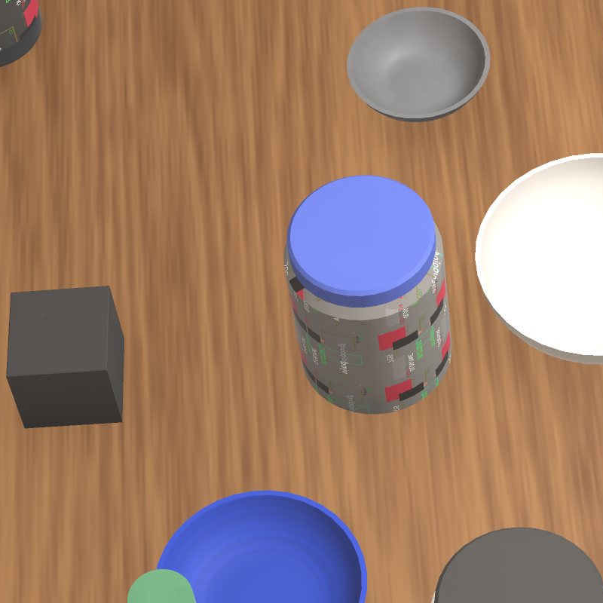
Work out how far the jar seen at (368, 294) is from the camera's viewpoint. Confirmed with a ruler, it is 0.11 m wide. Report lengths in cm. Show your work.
Physical span = 11.0 cm (from the question)
Endpoints: (291, 304), (445, 285)
Span in pixels = sqrt((445 - 291)^2 + (304 - 285)^2) = 155 px
Focal length: about 2570 px
Depth = focal length * physical span / span in pixels = 2570 * 11.0 / 155 = 182.4 cm
